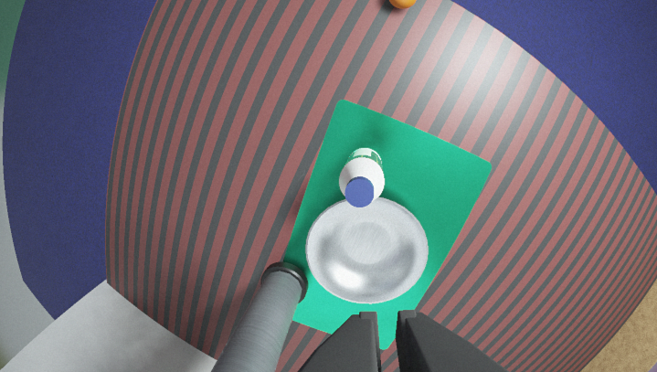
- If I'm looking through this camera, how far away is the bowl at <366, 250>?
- 0.465 m
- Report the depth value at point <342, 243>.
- 0.469 m
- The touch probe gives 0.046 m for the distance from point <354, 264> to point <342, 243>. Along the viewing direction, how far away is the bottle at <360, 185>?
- 0.281 m
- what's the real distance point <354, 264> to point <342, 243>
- 0.046 m
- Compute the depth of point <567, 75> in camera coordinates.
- 1.033 m
